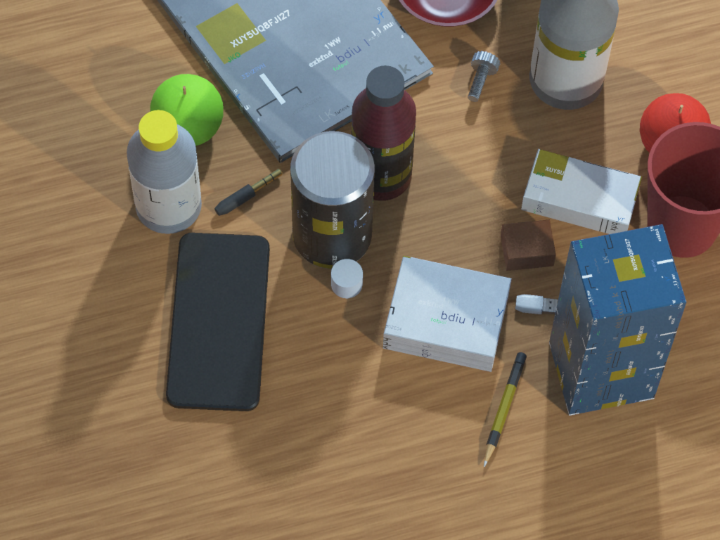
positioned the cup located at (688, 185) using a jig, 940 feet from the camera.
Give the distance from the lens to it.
940 feet can't be right. It looks like about 6.2 feet.
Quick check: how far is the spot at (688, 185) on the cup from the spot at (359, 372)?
1 foot.
